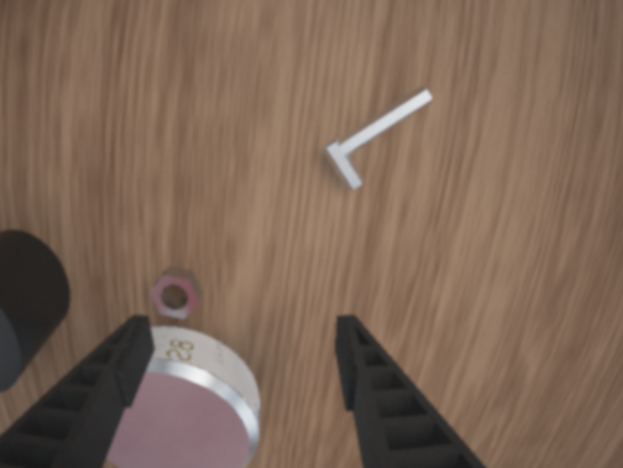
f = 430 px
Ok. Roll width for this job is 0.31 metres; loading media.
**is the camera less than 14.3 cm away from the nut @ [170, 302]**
no

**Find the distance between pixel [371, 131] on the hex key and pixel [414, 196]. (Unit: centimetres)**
3.6 cm

